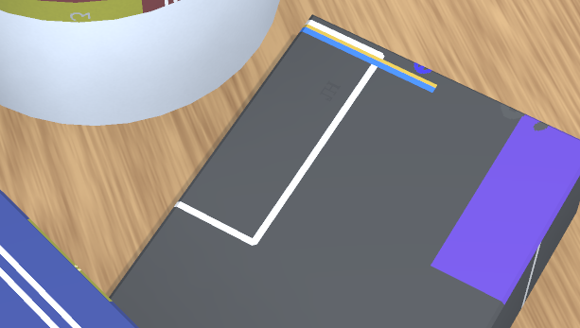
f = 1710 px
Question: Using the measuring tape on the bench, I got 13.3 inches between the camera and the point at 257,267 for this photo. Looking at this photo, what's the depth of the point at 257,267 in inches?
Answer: 13.3

